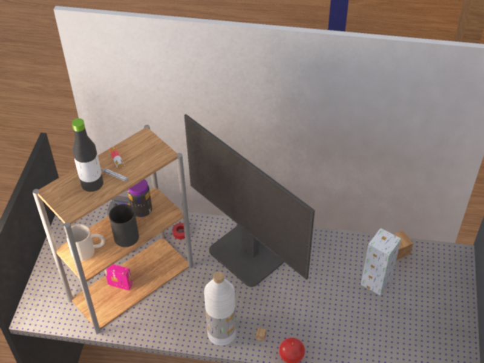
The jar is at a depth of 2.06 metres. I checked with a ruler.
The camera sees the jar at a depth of 2.06 metres.
